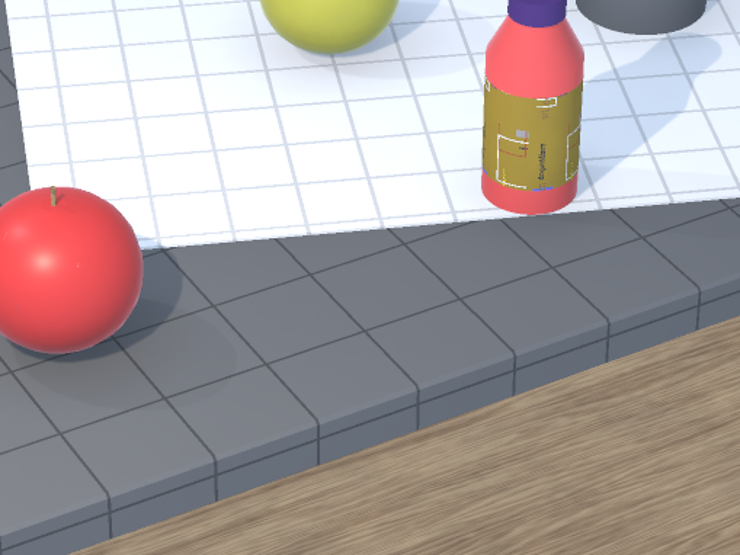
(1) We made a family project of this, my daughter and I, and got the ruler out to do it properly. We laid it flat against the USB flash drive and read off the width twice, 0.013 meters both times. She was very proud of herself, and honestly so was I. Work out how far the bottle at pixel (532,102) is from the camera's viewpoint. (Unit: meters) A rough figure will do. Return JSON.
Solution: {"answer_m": 1.6}
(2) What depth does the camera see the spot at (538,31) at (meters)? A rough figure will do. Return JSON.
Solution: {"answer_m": 1.6}
